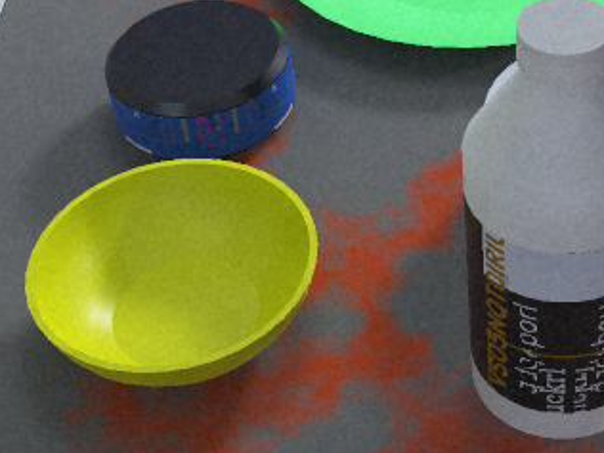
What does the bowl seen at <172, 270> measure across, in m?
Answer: 0.11 m.
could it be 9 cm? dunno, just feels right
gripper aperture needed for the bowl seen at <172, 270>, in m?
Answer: 0.11 m.
